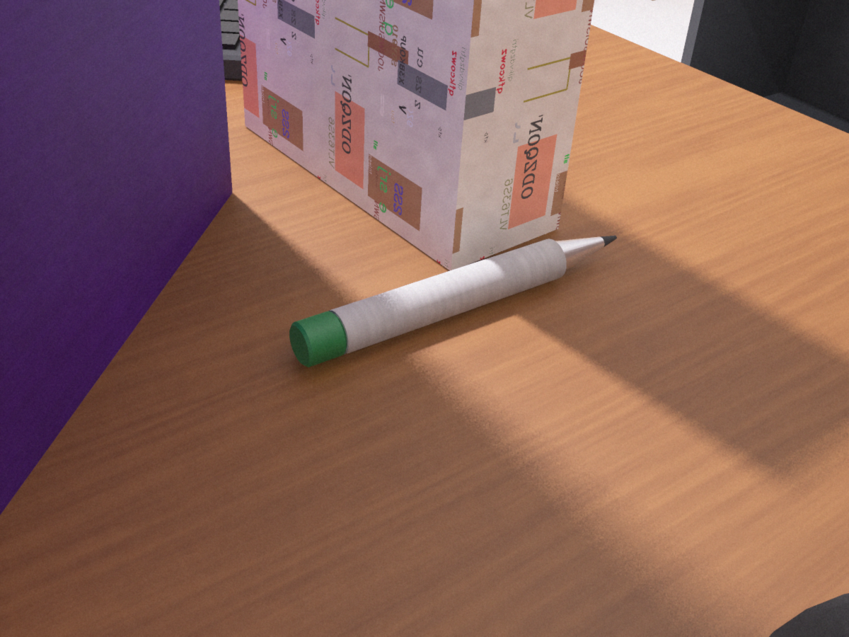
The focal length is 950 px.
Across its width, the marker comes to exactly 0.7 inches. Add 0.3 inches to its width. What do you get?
That would be 1 inch.
